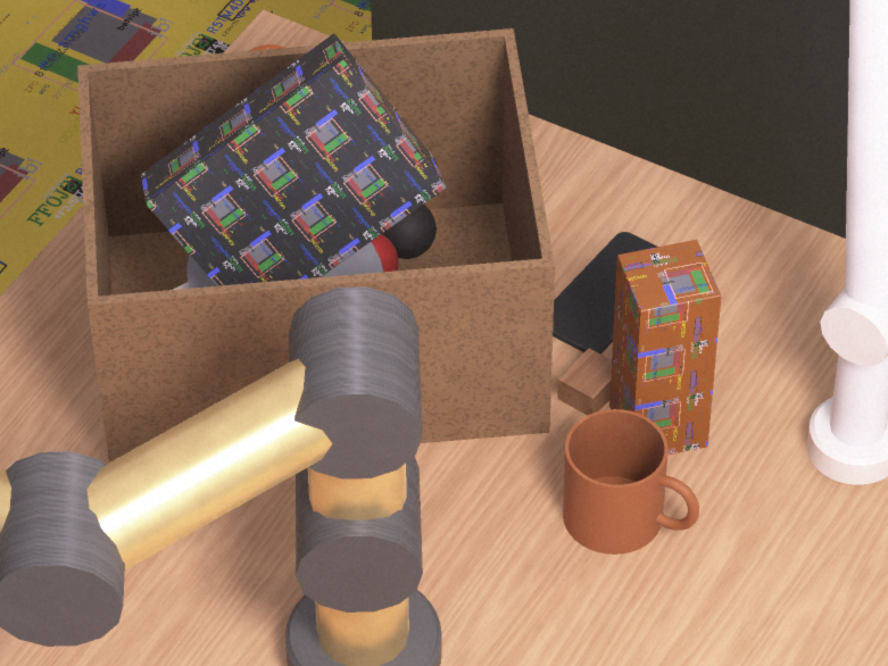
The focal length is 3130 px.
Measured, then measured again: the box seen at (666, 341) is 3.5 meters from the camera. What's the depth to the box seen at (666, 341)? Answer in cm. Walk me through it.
Depth ≈ 350.0 cm (your figure)
No estimate is needed, so the answer is 350.0 cm.
